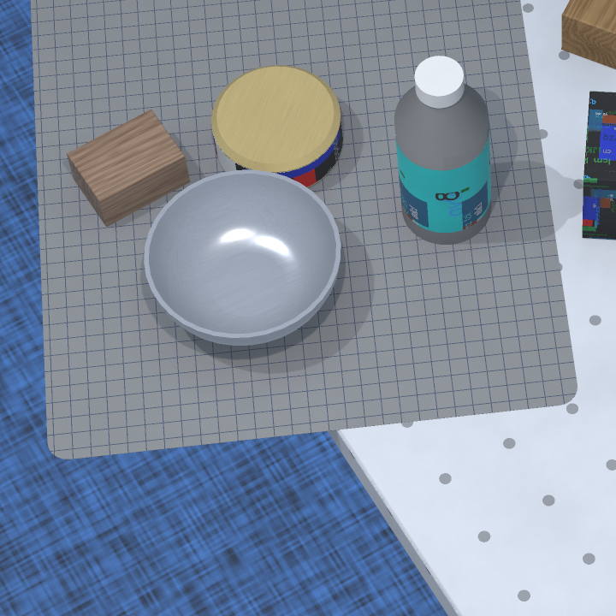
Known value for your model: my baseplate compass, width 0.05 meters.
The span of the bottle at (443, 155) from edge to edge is 0.06 meters.
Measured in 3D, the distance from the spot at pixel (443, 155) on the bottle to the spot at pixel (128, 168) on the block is 0.22 meters.
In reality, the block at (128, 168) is 0.07 meters wide.
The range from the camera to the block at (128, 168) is 1.79 meters.
